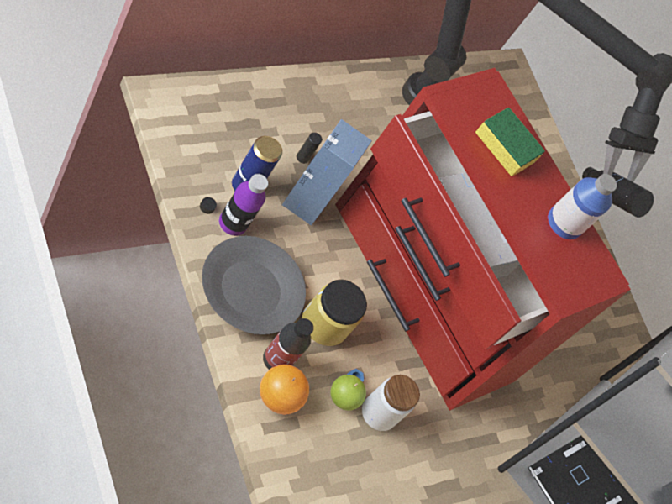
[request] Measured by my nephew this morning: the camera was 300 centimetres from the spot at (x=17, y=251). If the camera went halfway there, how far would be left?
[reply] 150 centimetres
